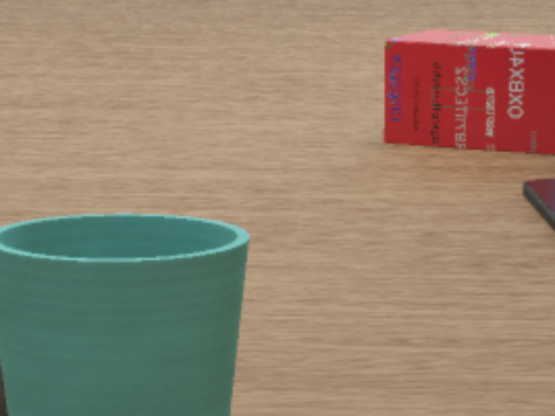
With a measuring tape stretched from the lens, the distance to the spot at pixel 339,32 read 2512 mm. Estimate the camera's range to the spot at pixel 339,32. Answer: 2512 mm from the camera.
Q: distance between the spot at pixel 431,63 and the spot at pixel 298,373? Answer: It comes to 689 mm.
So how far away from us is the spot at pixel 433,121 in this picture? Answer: 1666 mm.
